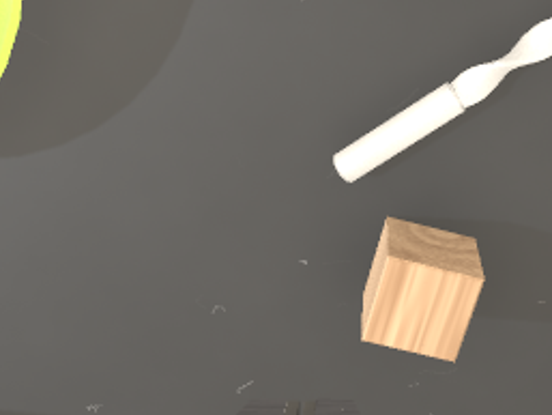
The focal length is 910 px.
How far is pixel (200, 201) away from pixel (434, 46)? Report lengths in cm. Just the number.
11.5
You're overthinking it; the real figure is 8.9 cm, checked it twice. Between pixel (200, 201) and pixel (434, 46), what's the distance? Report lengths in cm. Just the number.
8.9
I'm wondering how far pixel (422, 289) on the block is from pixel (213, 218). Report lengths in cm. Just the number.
7.3
